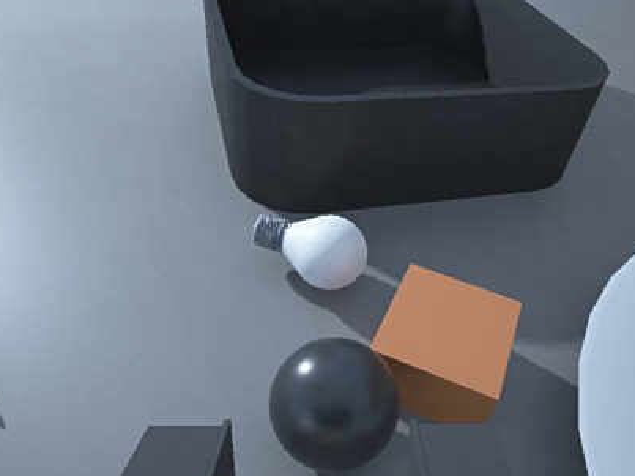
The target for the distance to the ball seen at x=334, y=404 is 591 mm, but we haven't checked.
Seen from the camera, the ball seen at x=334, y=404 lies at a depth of 120 mm.
